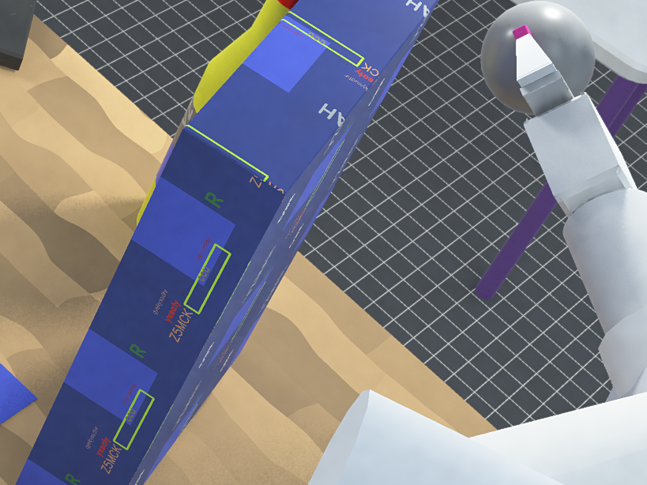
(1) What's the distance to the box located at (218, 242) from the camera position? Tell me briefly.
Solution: 928 millimetres, roughly.
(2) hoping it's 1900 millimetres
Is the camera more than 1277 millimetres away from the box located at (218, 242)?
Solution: No.
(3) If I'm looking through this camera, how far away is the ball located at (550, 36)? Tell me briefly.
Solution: Looks like 1123 millimetres.
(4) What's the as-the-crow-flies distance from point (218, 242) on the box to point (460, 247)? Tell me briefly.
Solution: approx 1891 millimetres
